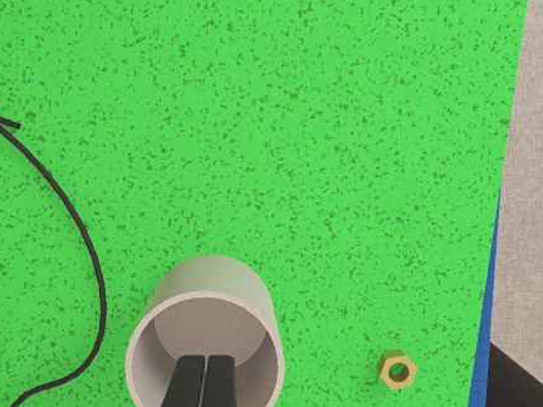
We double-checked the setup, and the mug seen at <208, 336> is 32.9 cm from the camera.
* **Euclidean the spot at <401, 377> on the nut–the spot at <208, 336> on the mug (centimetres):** 11.8
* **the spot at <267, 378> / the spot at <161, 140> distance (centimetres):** 14.3
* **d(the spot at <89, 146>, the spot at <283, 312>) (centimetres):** 14.9
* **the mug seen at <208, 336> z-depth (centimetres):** 32.9
